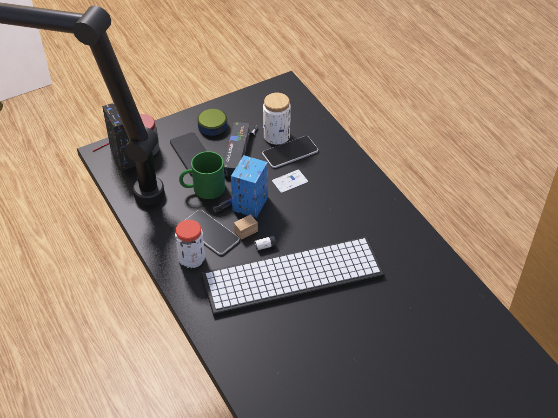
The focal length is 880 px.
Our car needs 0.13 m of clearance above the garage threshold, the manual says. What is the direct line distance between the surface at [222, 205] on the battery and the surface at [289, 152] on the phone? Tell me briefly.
Around 0.28 m, point to point.
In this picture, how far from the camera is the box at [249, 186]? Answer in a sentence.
It's about 2.23 m away.
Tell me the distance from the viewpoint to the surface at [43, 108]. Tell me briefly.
Somewhere near 3.96 m.
